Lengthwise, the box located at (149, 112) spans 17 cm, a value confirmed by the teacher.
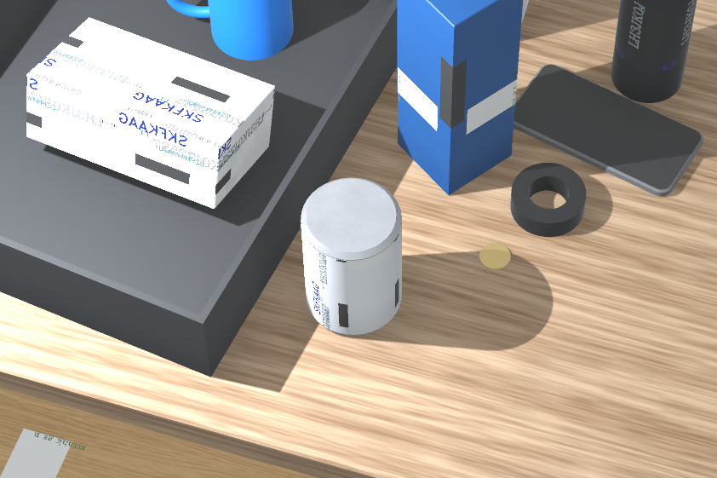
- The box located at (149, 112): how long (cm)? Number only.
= 17
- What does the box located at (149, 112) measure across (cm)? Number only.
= 10
